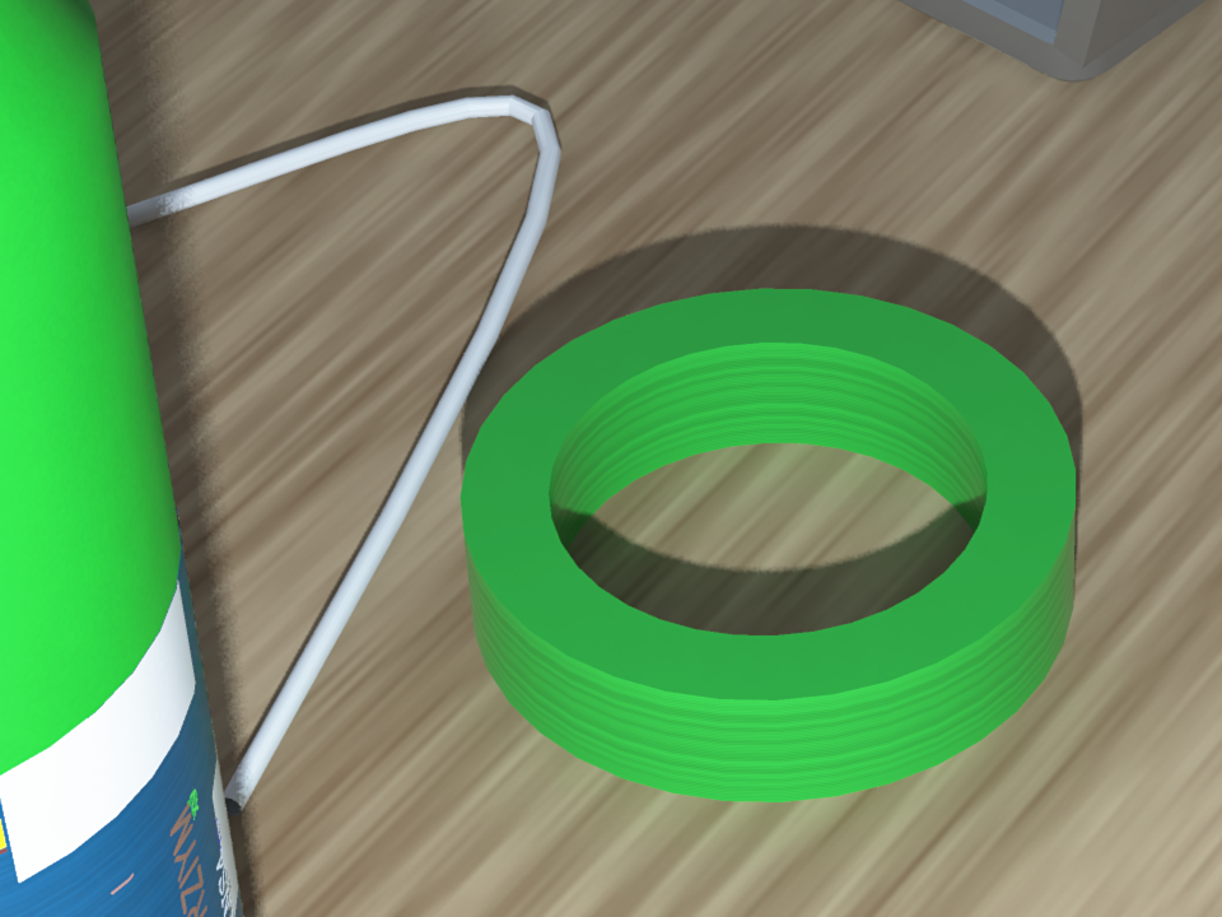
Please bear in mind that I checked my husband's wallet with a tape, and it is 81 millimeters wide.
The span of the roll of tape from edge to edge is 104 millimeters.
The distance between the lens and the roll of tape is 721 millimeters.
